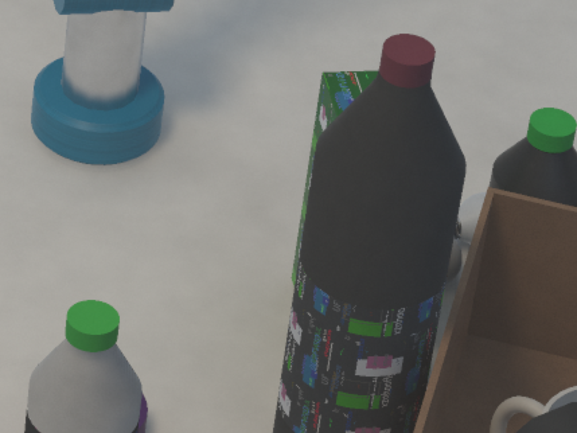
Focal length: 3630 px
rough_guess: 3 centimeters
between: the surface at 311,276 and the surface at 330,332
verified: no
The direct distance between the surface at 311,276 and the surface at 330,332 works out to 4 centimeters.
